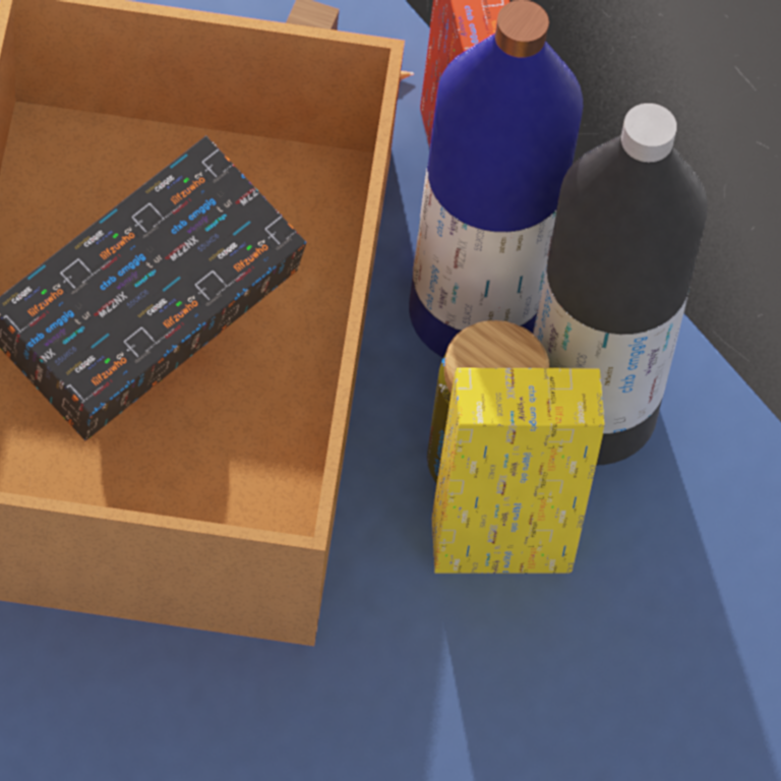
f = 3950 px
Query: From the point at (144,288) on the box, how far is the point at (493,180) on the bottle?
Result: About 0.22 m.
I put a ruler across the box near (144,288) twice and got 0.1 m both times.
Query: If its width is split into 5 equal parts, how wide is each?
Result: 0.02 m.
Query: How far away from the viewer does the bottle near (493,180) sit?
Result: About 2.36 m.
